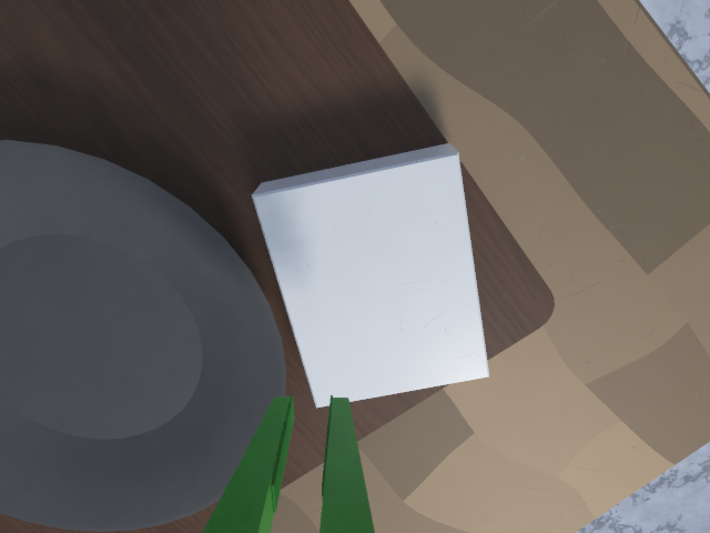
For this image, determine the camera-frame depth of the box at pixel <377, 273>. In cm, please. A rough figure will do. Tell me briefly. It's roughly 19cm from the lens.
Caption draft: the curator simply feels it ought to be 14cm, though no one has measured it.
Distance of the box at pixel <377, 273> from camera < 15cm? No.
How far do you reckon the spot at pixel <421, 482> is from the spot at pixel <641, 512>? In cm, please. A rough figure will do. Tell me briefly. The distance is about 165cm.
